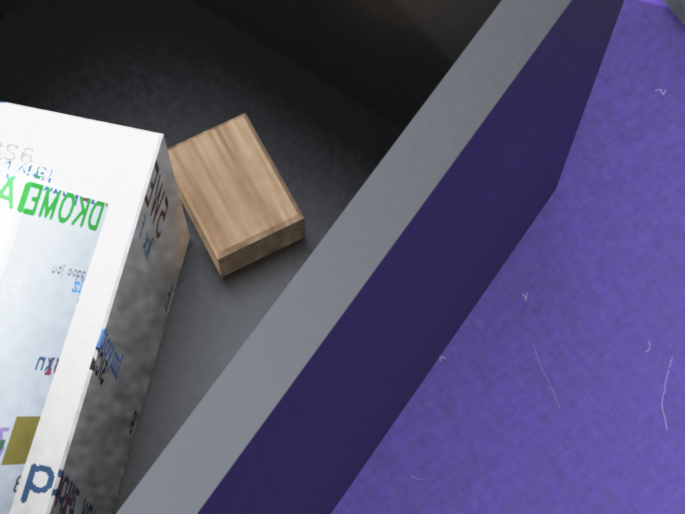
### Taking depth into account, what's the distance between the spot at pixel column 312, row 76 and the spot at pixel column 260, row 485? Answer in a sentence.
The distance from the spot at pixel column 312, row 76 to the spot at pixel column 260, row 485 is 21.2 centimetres.

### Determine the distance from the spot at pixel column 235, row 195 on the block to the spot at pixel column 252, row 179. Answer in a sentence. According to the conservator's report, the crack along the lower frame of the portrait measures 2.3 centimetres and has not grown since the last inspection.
The direct distance between the spot at pixel column 235, row 195 on the block and the spot at pixel column 252, row 179 works out to 0.7 centimetres.

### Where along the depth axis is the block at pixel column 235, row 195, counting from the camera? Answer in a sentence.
Relative to the camera, the block at pixel column 235, row 195 sits at a depth of 42.4 centimetres.

